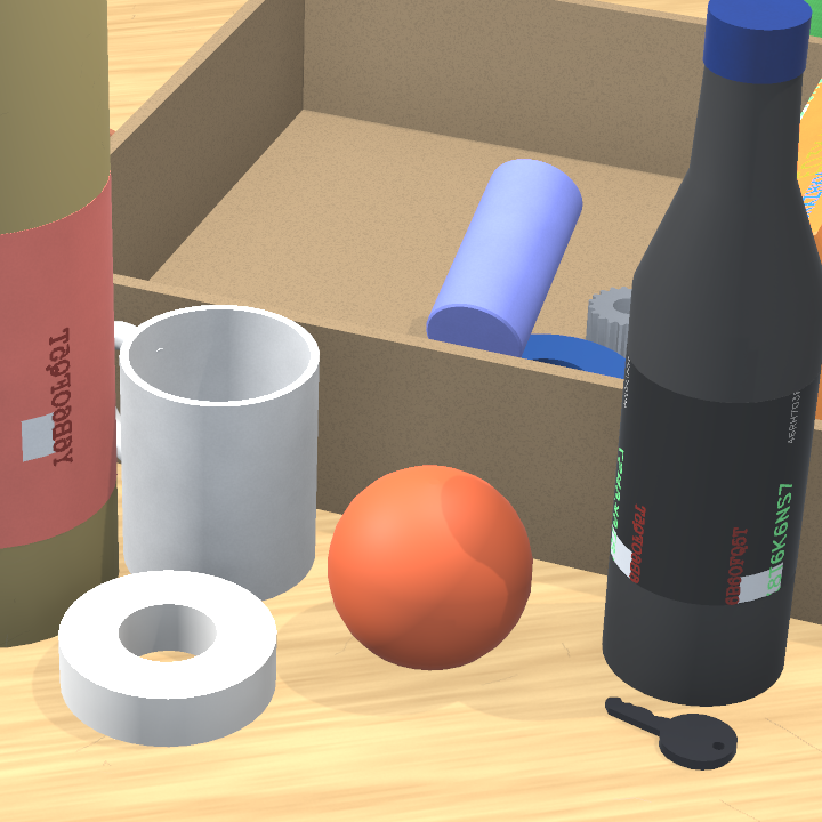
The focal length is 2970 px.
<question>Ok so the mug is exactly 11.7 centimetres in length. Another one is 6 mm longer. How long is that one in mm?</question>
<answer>123 mm</answer>
